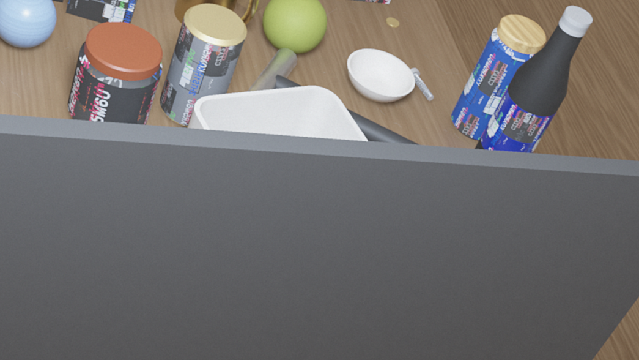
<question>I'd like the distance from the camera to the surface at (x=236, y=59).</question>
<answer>It's roughly 129 cm from the lens.</answer>
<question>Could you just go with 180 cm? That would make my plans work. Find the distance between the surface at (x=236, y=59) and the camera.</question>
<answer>The depth is 129 cm.</answer>
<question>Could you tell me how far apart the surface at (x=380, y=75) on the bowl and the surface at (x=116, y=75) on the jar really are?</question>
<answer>Roughly 39 cm.</answer>
